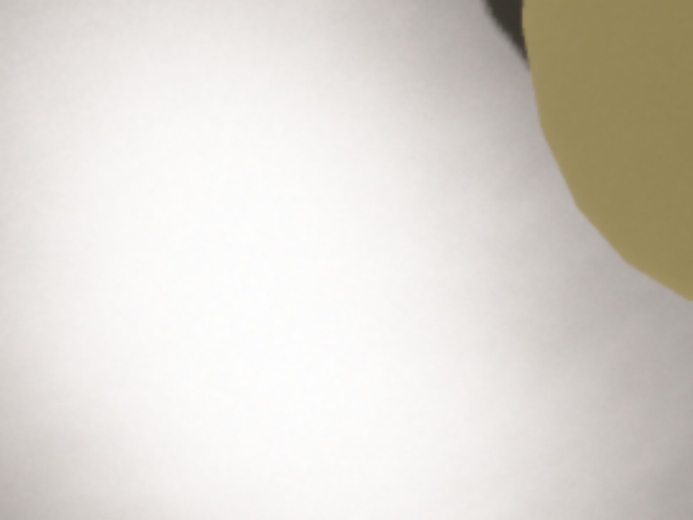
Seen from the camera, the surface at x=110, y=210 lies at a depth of 21 cm.
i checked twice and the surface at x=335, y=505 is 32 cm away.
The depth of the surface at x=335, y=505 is 32 cm.
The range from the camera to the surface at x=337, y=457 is 31 cm.
